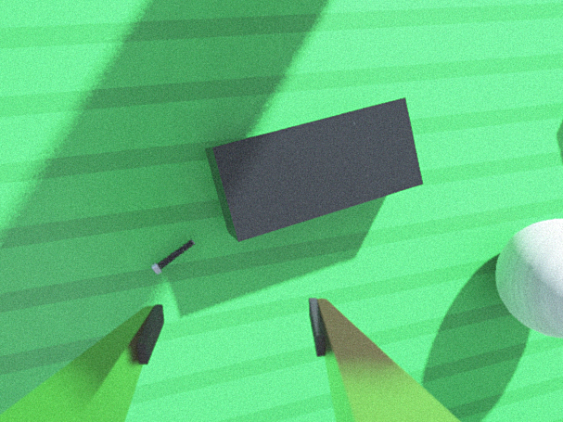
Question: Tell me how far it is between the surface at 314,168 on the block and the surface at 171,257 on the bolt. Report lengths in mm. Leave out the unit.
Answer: 81

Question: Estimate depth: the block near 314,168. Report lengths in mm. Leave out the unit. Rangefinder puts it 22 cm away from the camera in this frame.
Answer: 220

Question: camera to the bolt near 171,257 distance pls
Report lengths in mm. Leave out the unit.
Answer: 231

